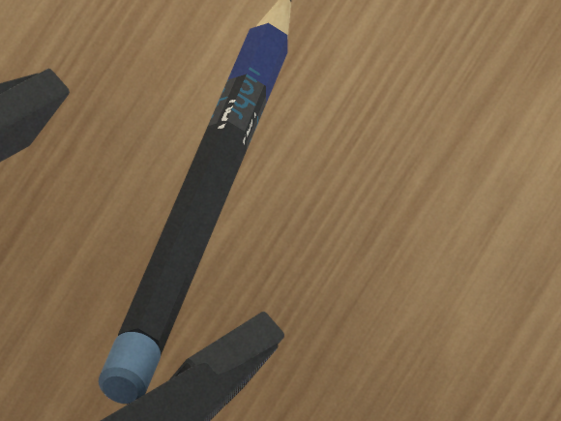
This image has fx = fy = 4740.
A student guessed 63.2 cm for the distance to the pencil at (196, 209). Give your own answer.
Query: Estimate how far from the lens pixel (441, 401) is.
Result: Relative to the camera, pixel (441, 401) sits at a depth of 188.9 cm.
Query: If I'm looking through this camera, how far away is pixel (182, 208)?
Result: Measured from the camera, pixel (182, 208) is 77.2 cm away.
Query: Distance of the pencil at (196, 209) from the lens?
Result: The pencil at (196, 209) is at a depth of 77.2 cm.
